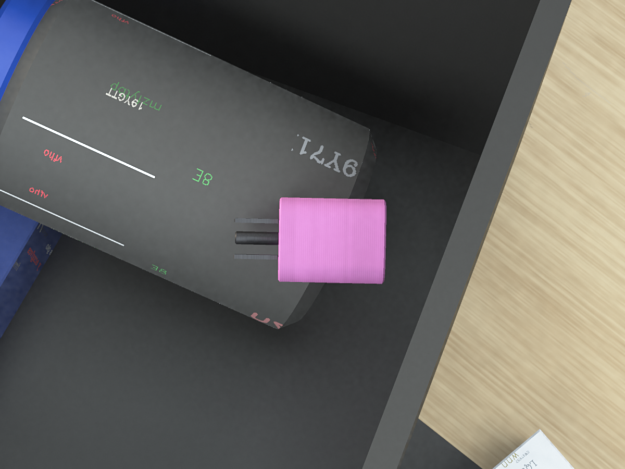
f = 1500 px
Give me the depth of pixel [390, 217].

652 mm

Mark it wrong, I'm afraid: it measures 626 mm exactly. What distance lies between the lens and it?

626 mm

